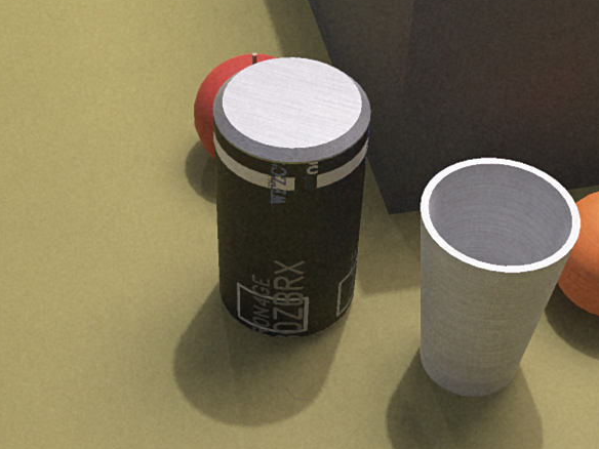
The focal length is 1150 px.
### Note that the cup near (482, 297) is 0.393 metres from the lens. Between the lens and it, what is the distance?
0.393 metres

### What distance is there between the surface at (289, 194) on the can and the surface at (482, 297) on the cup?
0.075 metres

